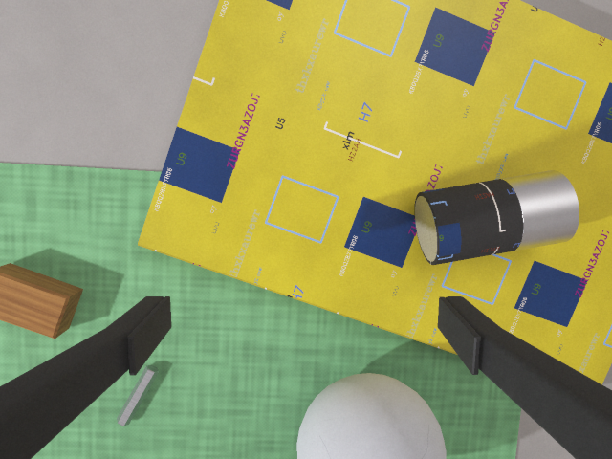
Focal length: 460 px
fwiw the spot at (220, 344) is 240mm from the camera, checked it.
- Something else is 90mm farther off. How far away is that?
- 330mm
